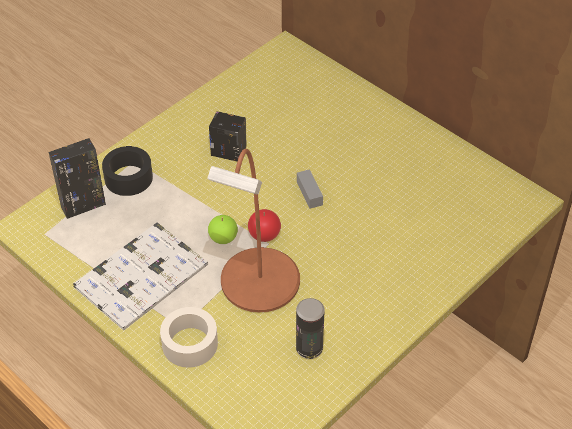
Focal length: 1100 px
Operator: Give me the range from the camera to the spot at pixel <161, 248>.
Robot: 2.32 meters
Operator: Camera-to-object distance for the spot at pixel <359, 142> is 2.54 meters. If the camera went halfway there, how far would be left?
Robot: 1.27 meters
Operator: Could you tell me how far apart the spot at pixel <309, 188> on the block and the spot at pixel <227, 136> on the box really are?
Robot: 0.22 meters
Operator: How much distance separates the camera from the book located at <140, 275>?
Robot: 2.27 meters
